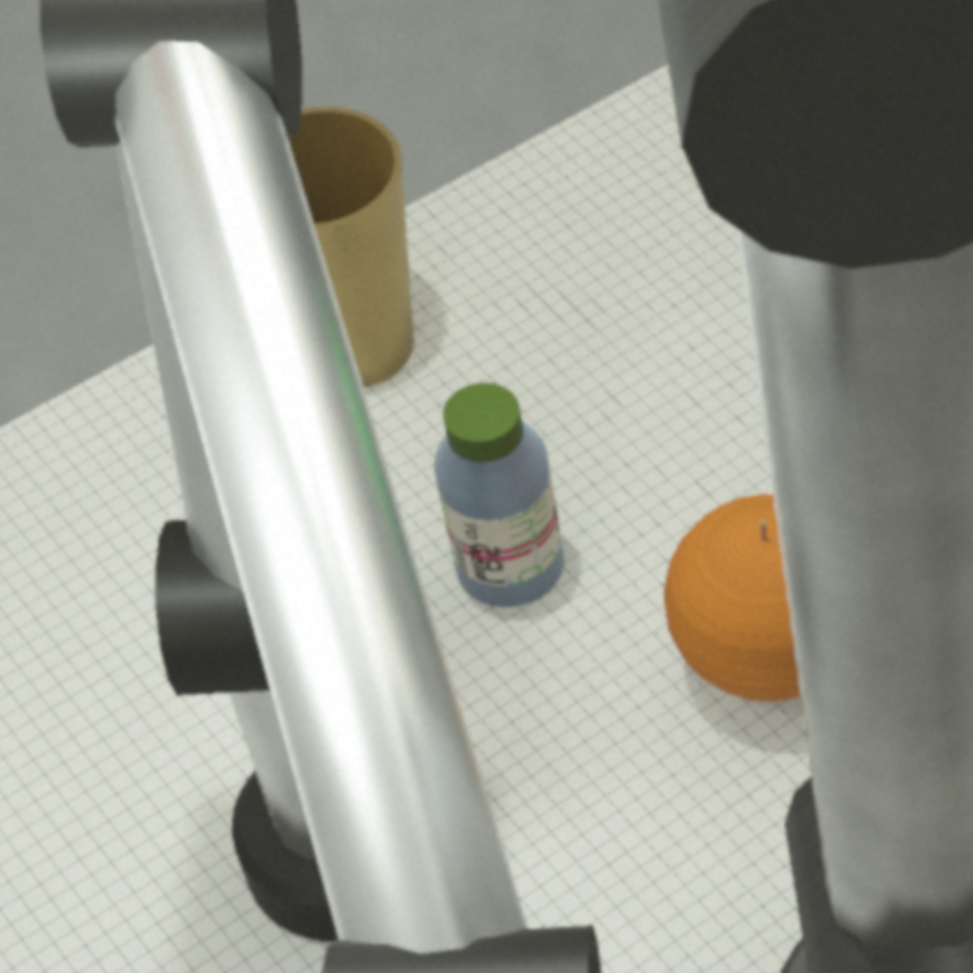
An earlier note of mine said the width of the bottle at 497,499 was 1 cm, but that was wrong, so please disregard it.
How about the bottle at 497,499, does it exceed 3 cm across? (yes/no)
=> Yes
